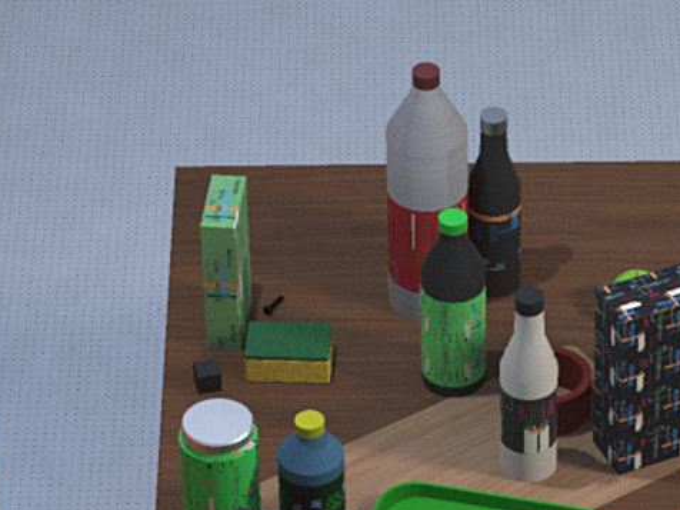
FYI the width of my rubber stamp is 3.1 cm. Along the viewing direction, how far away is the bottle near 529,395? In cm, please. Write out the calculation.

Physical size ~ 5.8 cm
Opposite edges: (500, 384), (556, 384)
Apparent size = 556 - 500 = 56 px
Focal length ~ 4320 px
Distance = focal length * physical size / apparent size = 4320 * 5.8 / 56 = 447.4 cm
